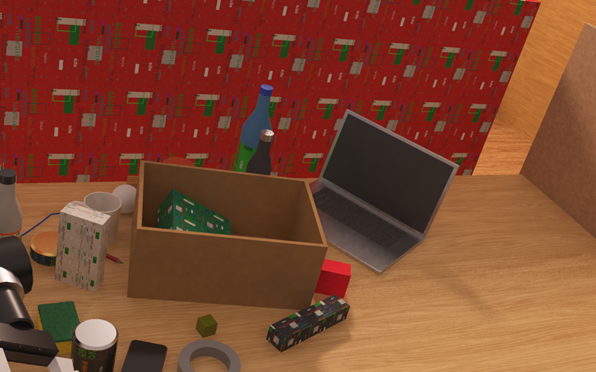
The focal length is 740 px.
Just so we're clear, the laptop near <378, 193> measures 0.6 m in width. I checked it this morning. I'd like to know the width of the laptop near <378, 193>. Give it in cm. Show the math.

True size = 60.0 cm (given)
No estimate is needed, so the answer is 60.0 cm.
